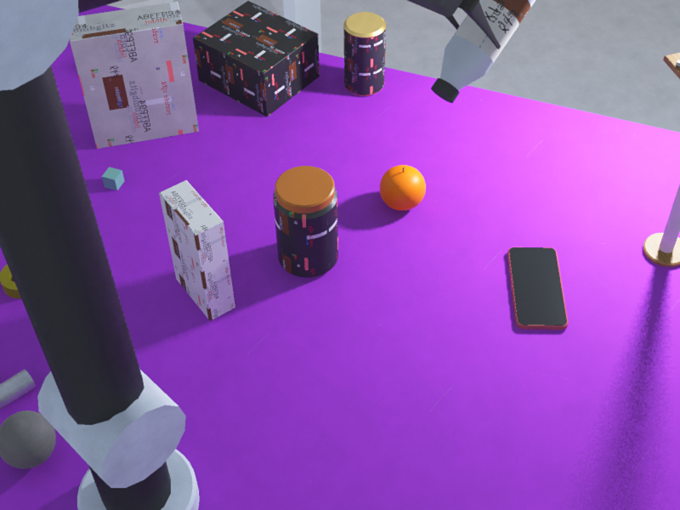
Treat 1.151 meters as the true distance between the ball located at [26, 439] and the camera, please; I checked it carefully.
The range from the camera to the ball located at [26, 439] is 1.151 meters.
